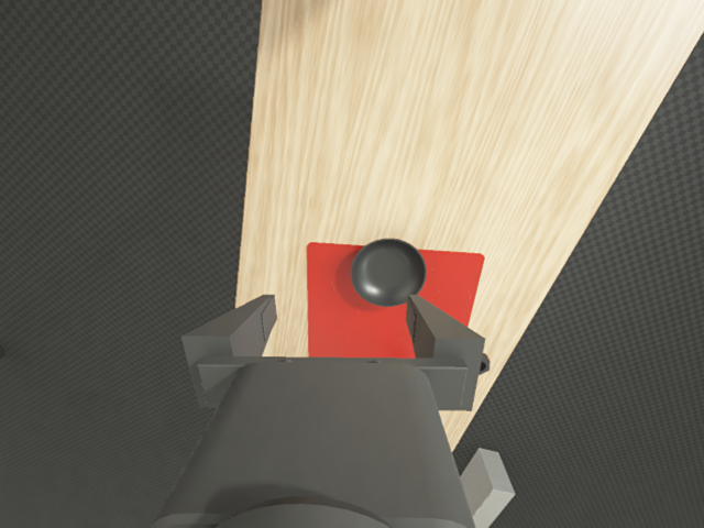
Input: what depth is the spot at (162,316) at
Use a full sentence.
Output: The camera is separated from the spot at (162,316) by 1547 mm.
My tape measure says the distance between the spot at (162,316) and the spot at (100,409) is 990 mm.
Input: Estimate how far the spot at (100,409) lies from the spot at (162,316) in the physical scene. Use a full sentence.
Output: The segment joining the spot at (162,316) and the spot at (100,409) has a length of 990 mm.
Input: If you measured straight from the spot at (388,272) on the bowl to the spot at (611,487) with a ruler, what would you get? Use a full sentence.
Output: The Euclidean distance from the spot at (388,272) on the bowl to the spot at (611,487) measures 2549 mm.
